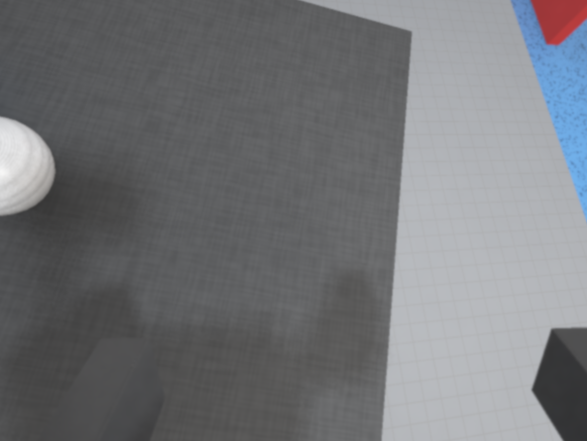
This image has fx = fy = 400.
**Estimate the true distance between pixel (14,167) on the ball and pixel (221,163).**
~91 millimetres.

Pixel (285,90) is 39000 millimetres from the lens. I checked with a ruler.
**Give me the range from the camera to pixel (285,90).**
Roughly 237 millimetres. The 39000 millimetres figure must have the wrong number or unit.

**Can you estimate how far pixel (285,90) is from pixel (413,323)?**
~150 millimetres.

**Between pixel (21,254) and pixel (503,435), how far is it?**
~245 millimetres.

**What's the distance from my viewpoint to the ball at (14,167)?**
~161 millimetres.

